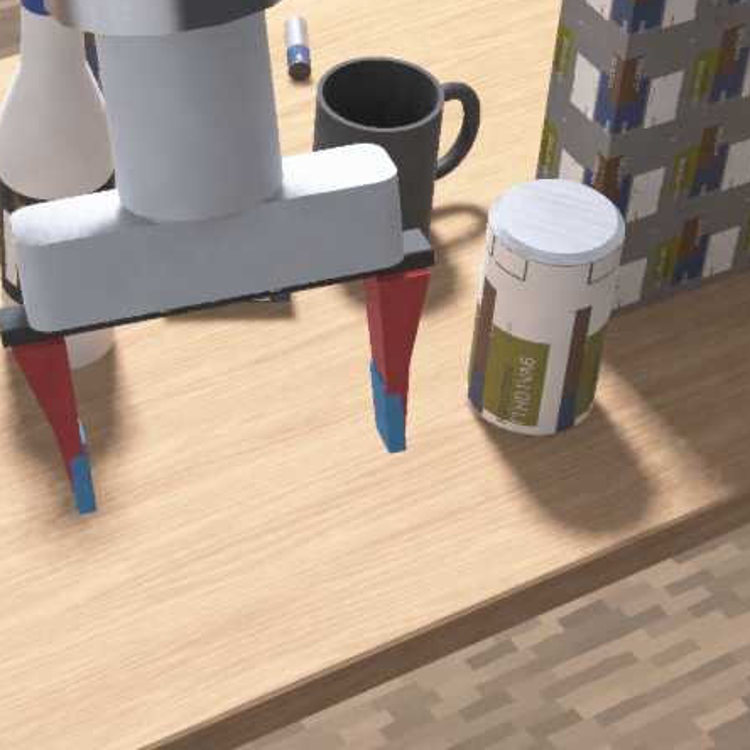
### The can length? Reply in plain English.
Roughly 0.131 m at its longest.

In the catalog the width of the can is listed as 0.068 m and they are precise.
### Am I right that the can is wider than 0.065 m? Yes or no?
yes

